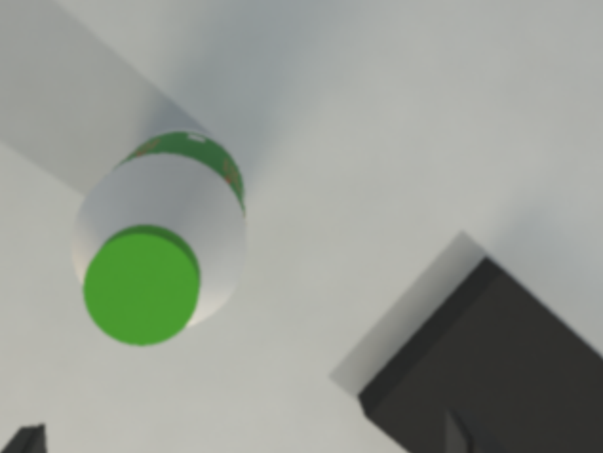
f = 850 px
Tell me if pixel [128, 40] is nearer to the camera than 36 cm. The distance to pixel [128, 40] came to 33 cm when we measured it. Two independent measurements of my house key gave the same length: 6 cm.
Yes.
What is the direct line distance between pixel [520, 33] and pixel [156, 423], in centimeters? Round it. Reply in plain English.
Measured in 3D, the distance from pixel [520, 33] to pixel [156, 423] is 22 cm.
